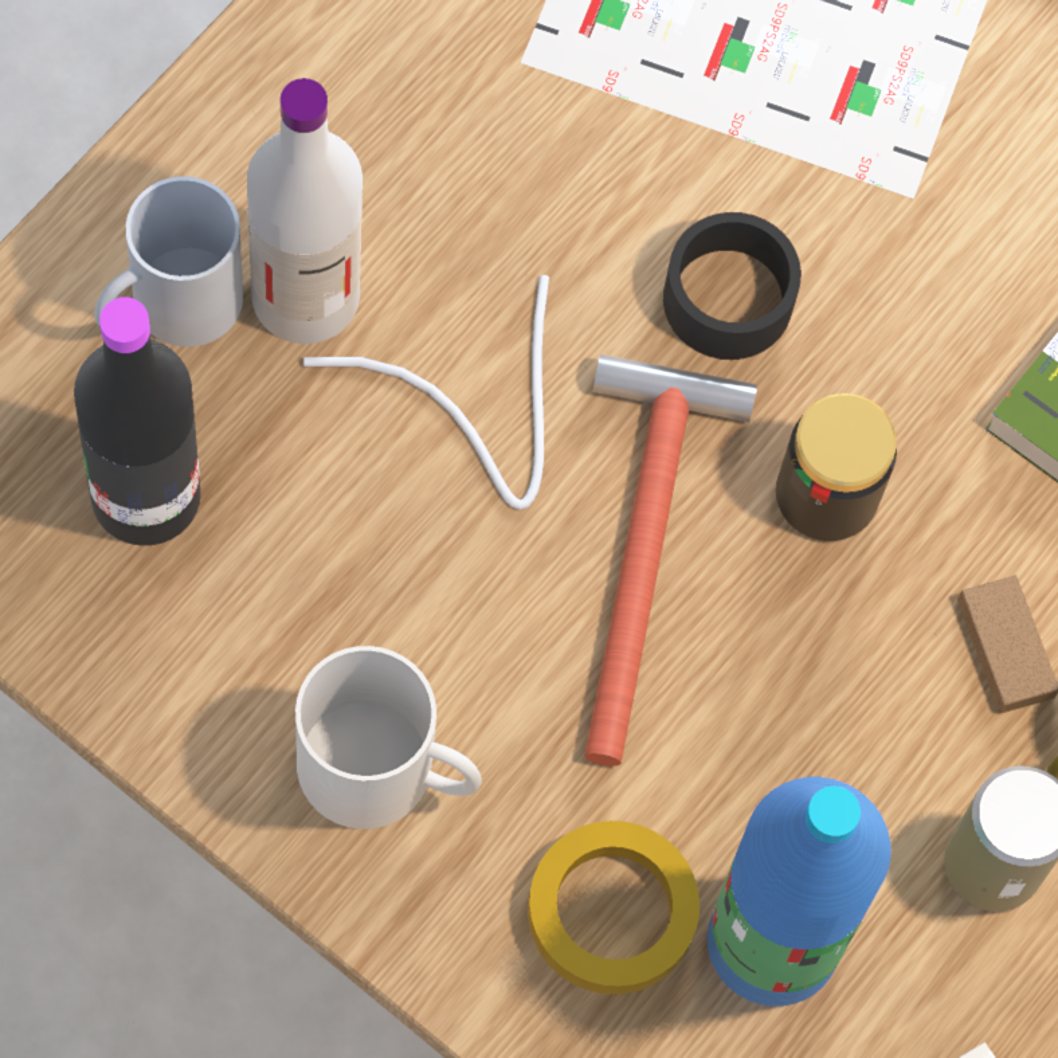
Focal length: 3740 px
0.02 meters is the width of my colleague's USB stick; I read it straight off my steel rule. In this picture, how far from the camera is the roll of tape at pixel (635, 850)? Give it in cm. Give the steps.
Actual span ≈ 11.0 cm
Edges: (530, 890), (696, 924)
Apparent span = √((696 - 530)² + (924 - 890)²) = 169 px
Depth = focal length × actual span / apparent span = 3740 × 11.0 / 169 = 243.4 cm
